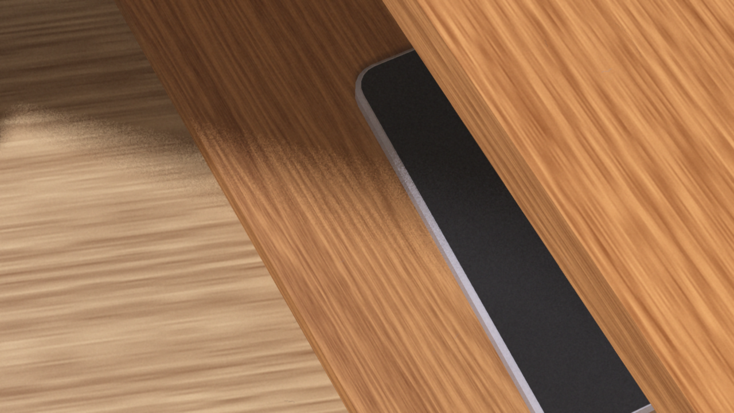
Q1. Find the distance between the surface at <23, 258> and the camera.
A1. about 52.5 centimeters

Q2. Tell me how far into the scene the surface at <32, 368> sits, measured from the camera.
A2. about 50.7 centimeters

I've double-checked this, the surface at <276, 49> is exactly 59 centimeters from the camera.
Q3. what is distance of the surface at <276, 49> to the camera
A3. 59 centimeters

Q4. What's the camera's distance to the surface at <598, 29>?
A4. about 27.6 centimeters

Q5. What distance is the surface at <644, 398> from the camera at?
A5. about 51.7 centimeters

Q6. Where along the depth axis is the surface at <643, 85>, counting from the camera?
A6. about 27 centimeters

